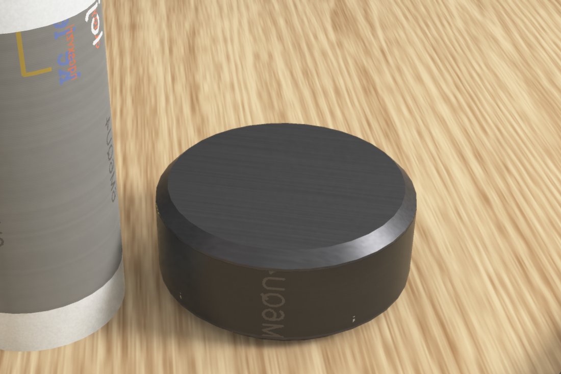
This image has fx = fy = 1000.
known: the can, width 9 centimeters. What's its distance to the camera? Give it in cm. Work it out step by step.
Physical span ≈ 9.0 cm (given)
Endpoints: (157, 231), (413, 231)
Span in the image = 413 - 157 = 256 px
Distance = focal length * physical span / span in the image = 1000 * 9.0 / 256 = 35.2 cm
